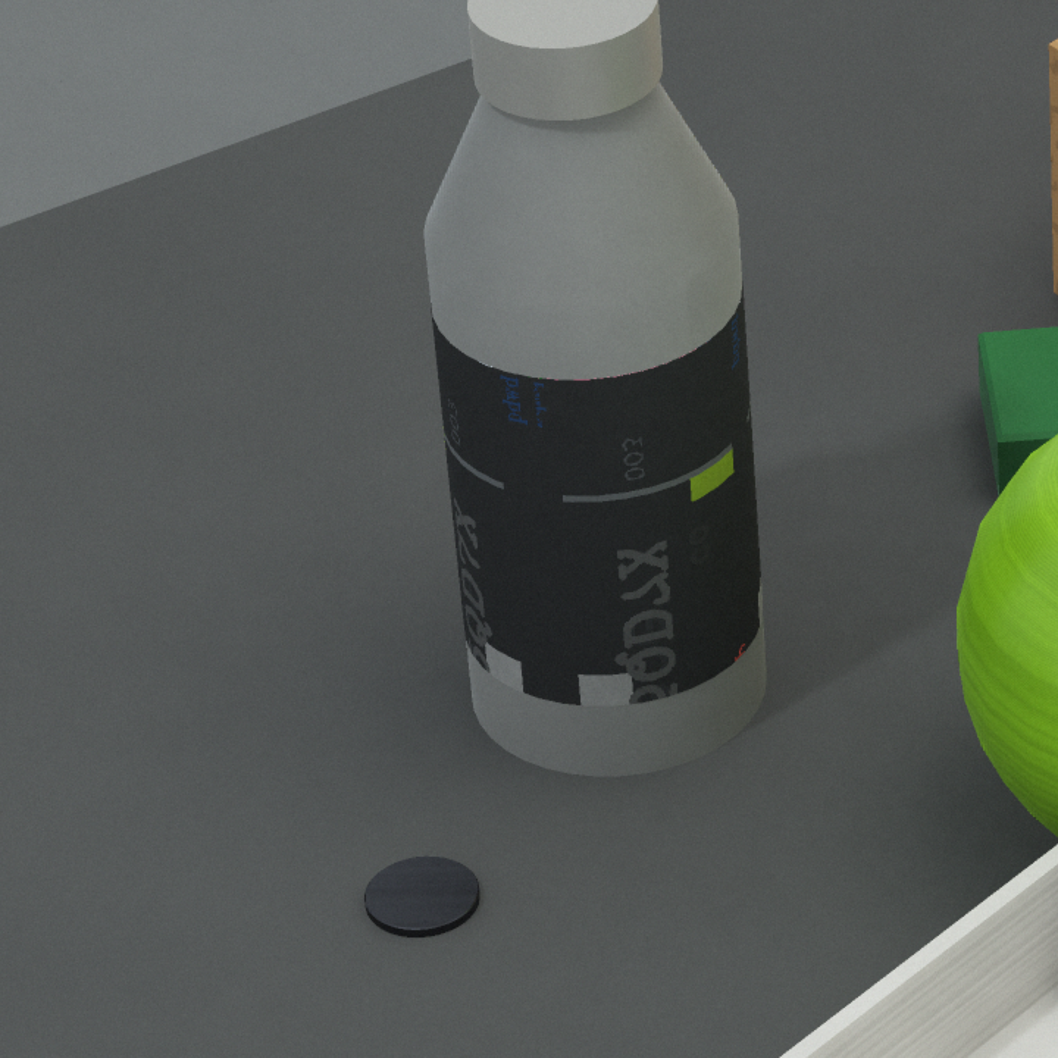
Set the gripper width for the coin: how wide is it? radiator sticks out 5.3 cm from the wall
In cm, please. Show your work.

Depth: about 84.0 cm
Opposite edges: (365, 897), (479, 897)
Size in the image = 479 - 365 = 114 px
Focal length: about 5150 px
True size = depth * size in the image / focal length = 84.0 * 114 / 5150 = 1.9 cm
